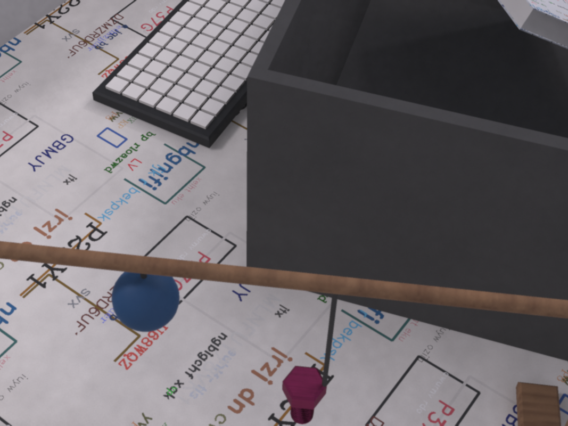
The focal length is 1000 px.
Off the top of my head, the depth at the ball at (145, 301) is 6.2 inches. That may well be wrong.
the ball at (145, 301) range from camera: 22.3 inches
